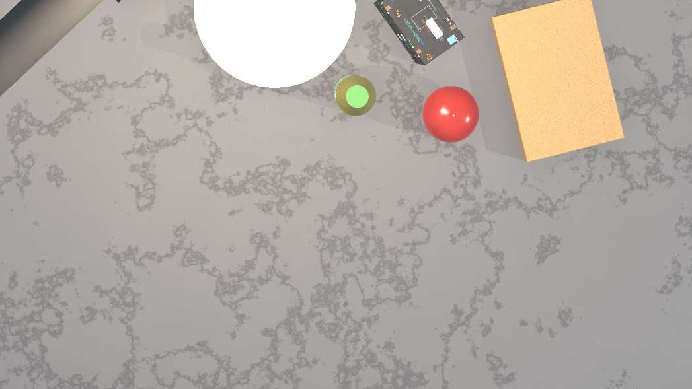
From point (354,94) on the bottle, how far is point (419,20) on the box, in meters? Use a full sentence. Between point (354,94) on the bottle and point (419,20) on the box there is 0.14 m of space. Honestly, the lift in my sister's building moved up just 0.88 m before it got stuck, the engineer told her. As the crow flies, point (354,94) on the bottle to point (419,20) on the box is 0.14 m.
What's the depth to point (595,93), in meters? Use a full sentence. Seen from the camera, point (595,93) lies at a depth of 3.55 m.
